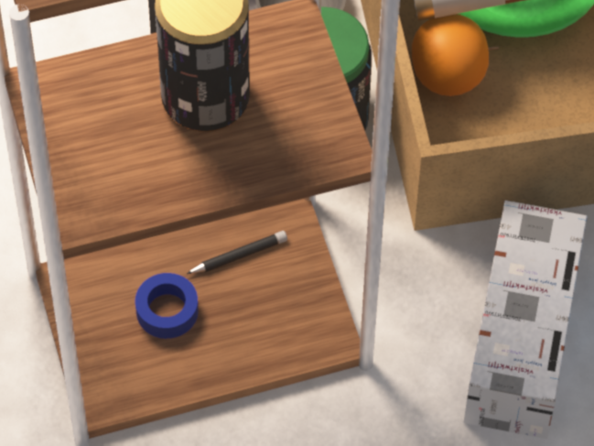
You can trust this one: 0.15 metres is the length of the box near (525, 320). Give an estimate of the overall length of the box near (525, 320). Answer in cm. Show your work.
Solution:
Actual span ≈ 15.0 cm (as stated)
There's nothing to calculate: the length is 15.0 cm.
